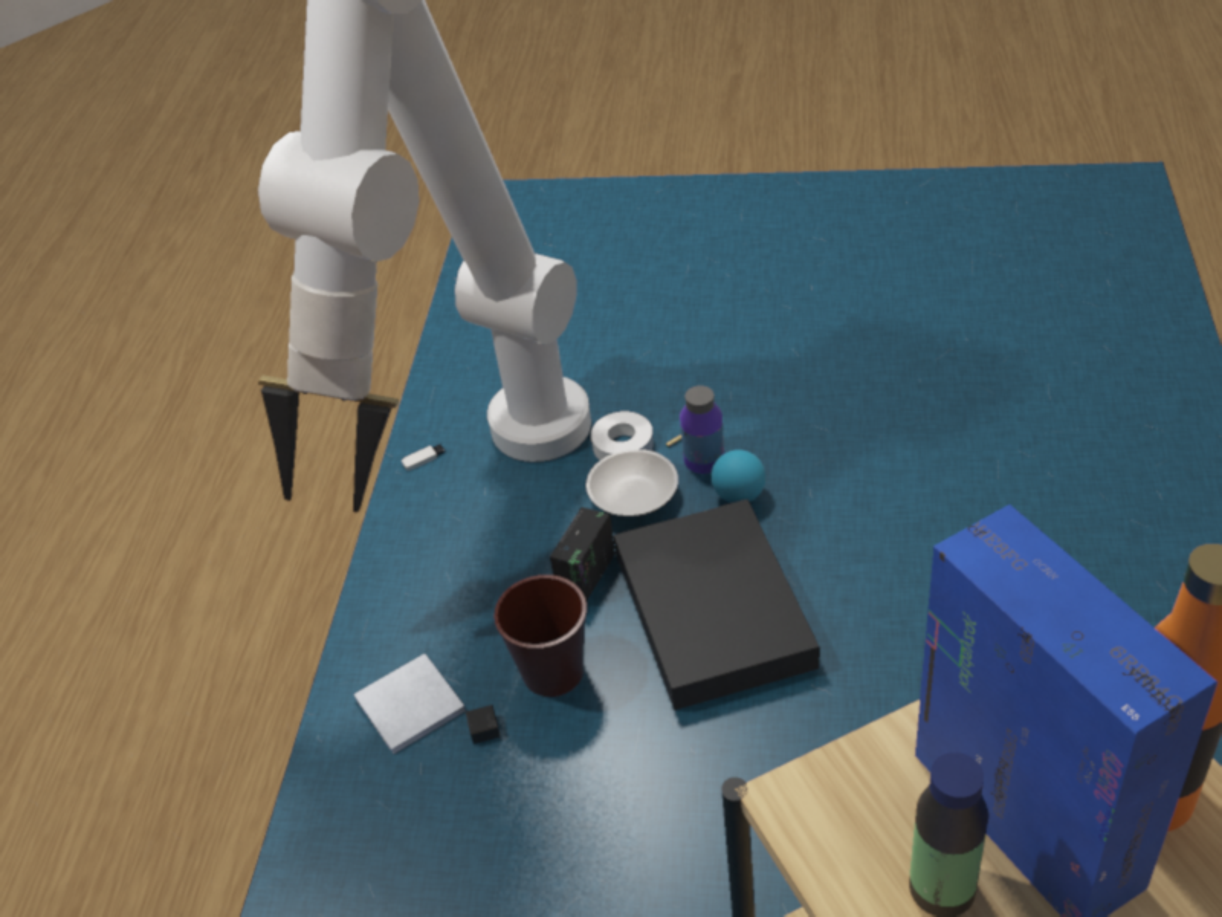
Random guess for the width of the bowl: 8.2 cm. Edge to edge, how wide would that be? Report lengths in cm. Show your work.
Distance from the camera ≈ 148.5 cm
Opposite edges: (587, 482), (675, 482)
Size in the image = 675 − 587 = 88 px
Focal length ≈ 1390 px
True size = distance from the camera × size in the image ÷ focal length = 148.5 × 88 ÷ 1390 = 9.4 cm
